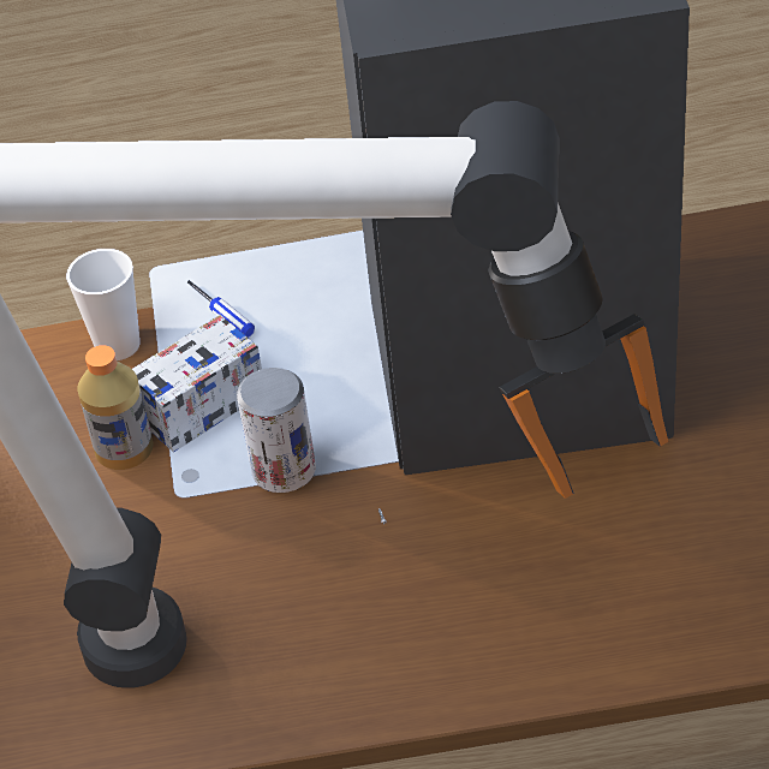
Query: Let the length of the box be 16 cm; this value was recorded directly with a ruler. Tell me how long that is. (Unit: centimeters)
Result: 16
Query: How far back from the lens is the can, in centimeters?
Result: 230
